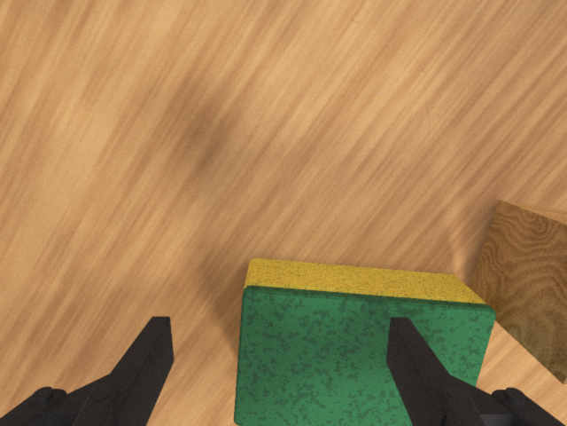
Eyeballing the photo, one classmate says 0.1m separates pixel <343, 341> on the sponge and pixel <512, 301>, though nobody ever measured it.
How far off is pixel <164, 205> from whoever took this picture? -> 0.173m
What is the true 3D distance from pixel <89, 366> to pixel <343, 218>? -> 0.166m
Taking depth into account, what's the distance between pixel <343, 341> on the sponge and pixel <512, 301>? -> 0.078m
